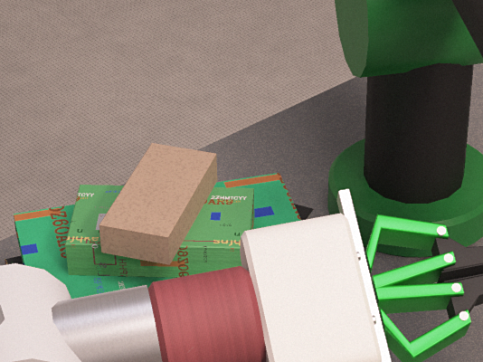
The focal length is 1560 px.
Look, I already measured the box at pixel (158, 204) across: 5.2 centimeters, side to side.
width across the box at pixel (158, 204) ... 5.2 centimeters.
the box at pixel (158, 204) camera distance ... 101.4 centimeters.
